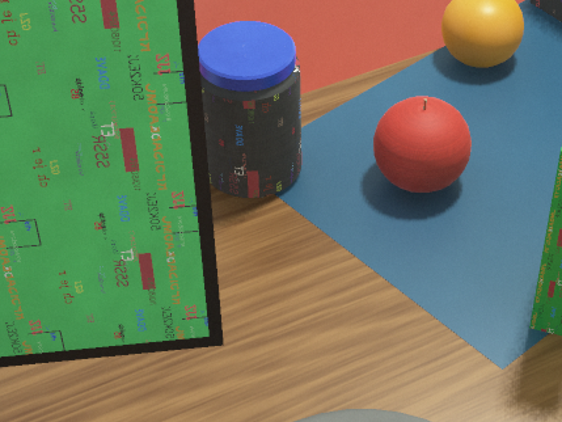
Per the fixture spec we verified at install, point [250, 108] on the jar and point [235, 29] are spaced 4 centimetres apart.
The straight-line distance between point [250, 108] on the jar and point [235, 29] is 4 centimetres.
